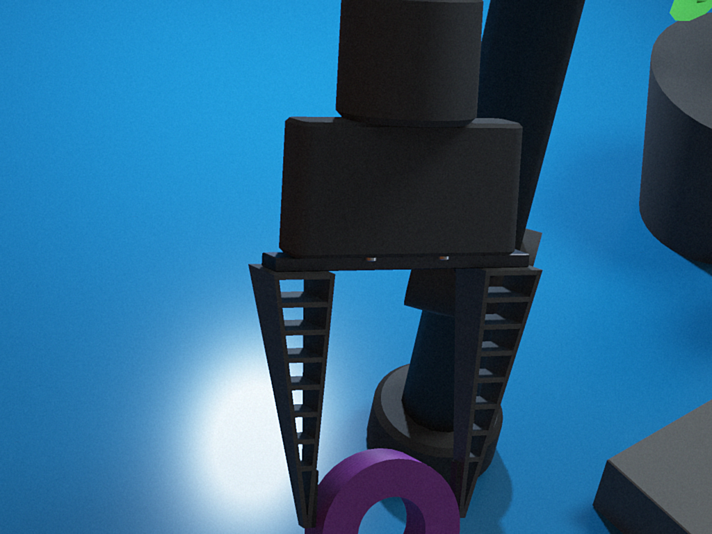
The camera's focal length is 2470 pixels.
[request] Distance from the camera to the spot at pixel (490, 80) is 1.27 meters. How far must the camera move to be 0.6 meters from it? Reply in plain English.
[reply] That comes to 0.67 meters.
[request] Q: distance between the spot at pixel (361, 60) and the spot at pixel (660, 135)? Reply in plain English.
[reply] It comes to 0.651 meters.
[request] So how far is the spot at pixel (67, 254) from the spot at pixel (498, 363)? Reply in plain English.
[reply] I get 0.578 meters.
